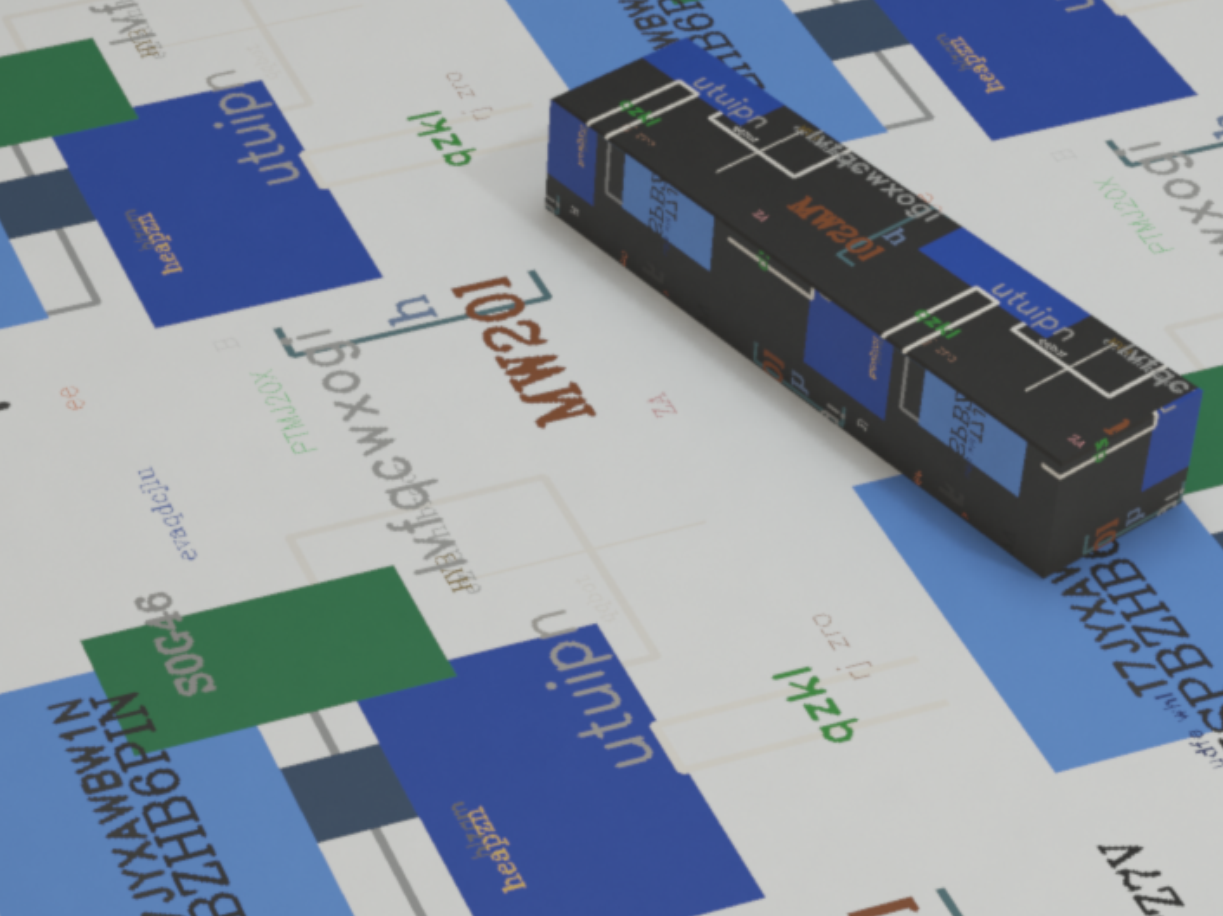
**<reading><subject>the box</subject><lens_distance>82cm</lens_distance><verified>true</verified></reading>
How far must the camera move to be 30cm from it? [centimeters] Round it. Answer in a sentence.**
It works out to 52cm.

